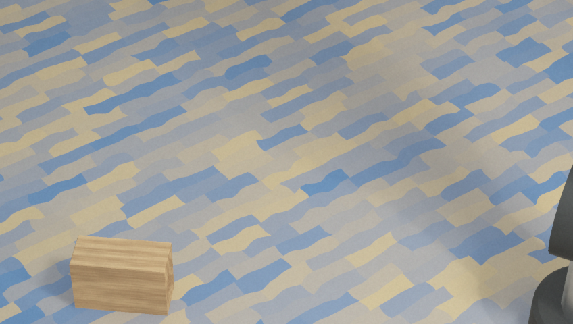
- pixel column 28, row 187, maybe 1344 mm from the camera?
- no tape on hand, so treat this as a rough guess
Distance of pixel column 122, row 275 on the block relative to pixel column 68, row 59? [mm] roughly 374 mm
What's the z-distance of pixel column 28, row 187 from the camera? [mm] roughly 1292 mm
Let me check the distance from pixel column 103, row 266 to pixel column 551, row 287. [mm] roughly 383 mm
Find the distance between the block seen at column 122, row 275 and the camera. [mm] roughly 1143 mm
